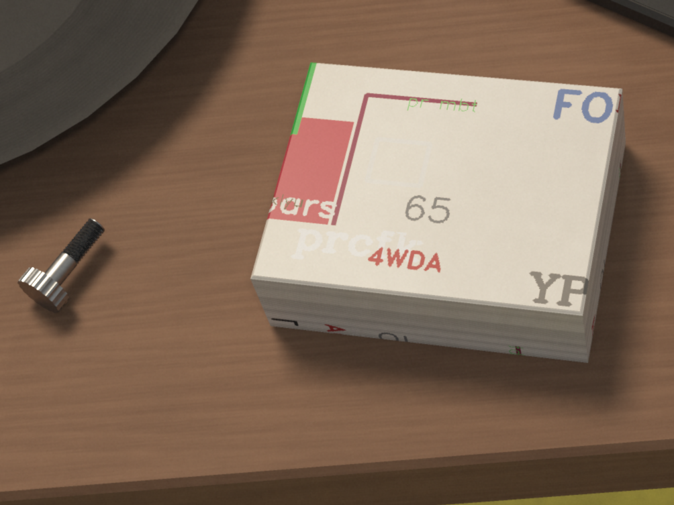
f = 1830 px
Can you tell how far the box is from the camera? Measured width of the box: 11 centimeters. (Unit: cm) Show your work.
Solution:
Actual size = 11.0 cm (from the question)
Edge pixels: (276, 187), (610, 226)
Size in pixels = sqrt((610 - 276)^2 + (226 - 187)^2) = 336 px
Depth = focal length * actual size / size in pixels = 1830 * 11.0 / 336 = 59.9 cm
